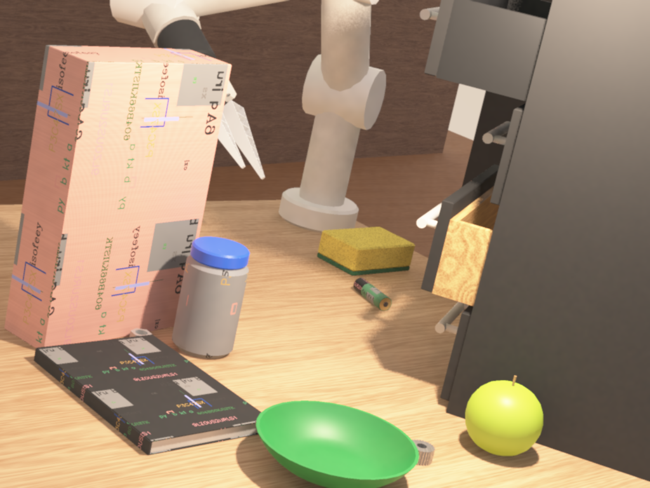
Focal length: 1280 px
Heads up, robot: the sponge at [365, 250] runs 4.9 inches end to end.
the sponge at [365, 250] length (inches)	4.9
